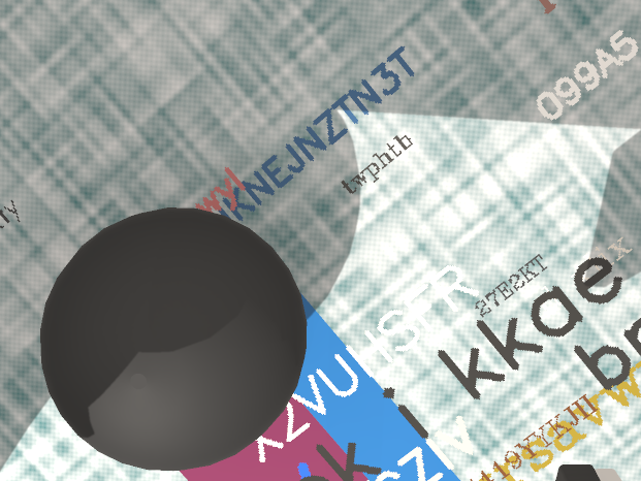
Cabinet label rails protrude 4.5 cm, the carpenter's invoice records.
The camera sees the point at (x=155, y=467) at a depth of 12.4 cm.
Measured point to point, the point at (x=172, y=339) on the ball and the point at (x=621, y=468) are 12.6 cm apart.
